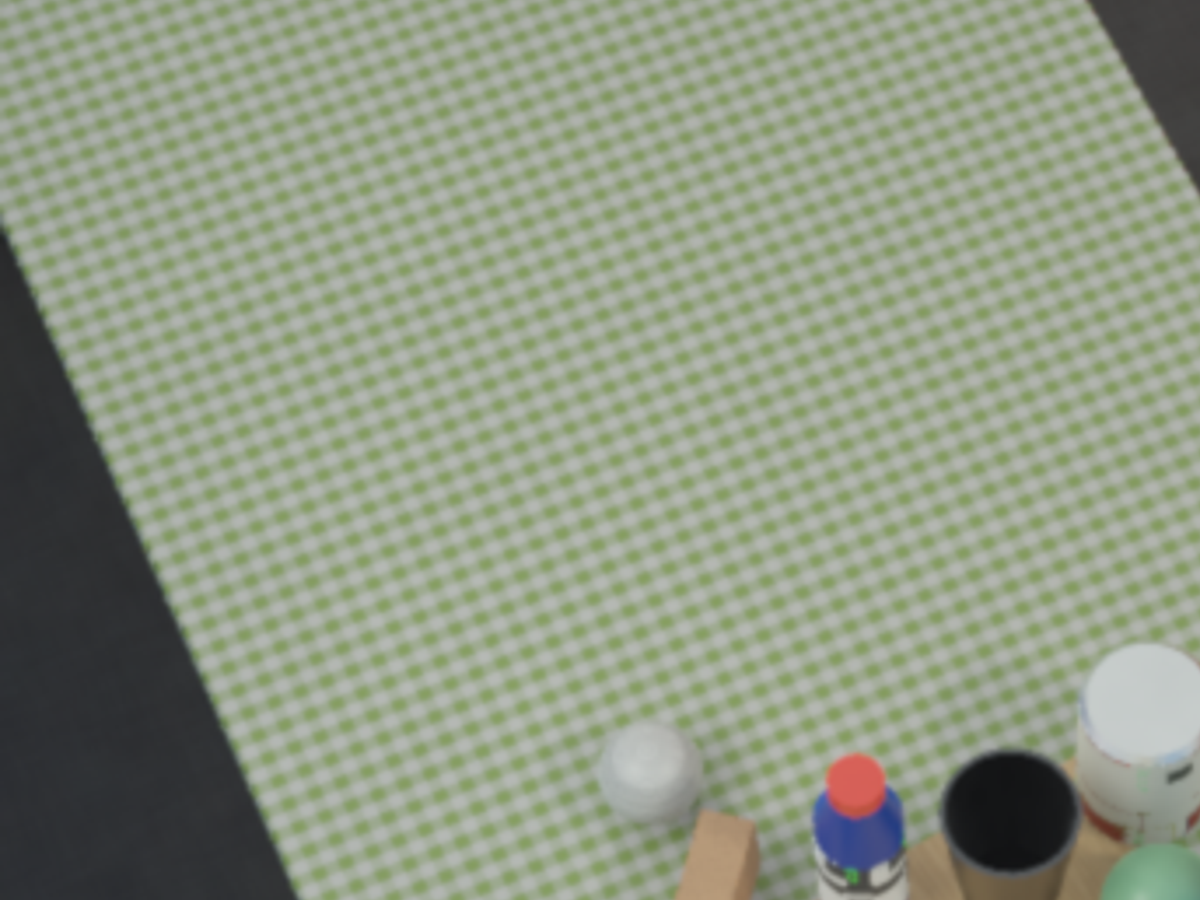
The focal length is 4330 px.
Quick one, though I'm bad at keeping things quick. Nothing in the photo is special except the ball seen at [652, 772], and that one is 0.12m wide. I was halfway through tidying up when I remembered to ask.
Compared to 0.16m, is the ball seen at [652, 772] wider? No
